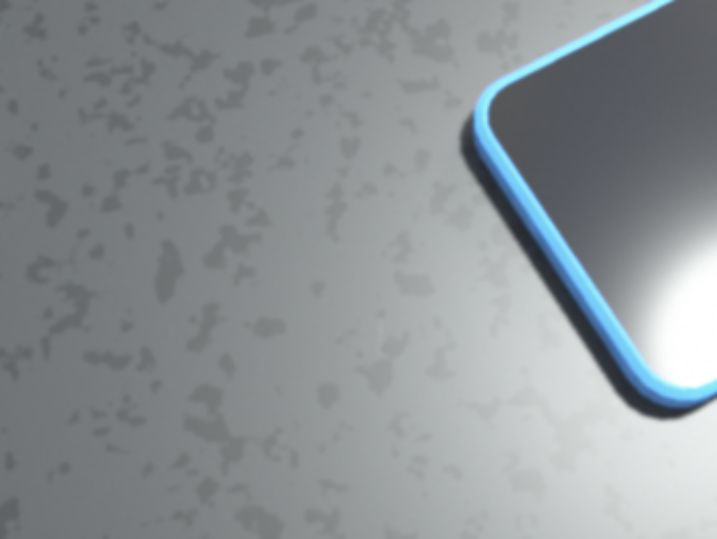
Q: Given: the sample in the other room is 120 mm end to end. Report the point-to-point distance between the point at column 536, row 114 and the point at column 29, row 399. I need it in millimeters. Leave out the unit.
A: 103
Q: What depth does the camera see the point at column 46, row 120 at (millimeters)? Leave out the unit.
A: 232
